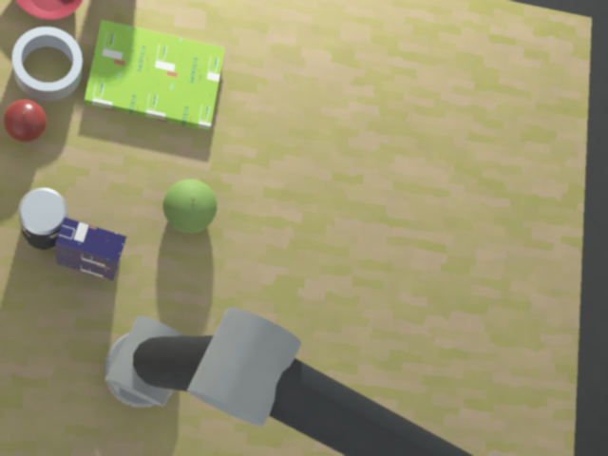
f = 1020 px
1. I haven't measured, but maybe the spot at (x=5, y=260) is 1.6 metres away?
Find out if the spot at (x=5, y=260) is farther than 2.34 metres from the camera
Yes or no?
No.
